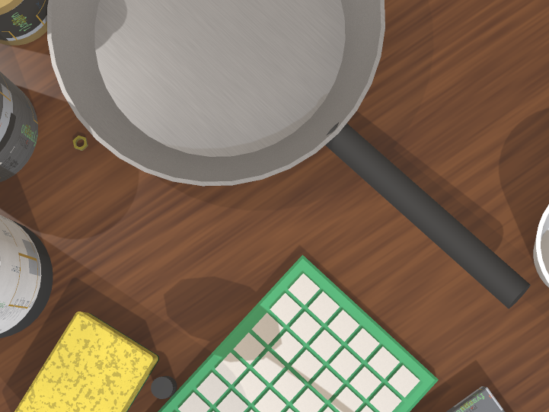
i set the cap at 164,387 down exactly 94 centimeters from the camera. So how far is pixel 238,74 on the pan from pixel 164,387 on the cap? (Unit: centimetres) 25.3 centimeters
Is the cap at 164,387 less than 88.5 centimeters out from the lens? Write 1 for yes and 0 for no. 0
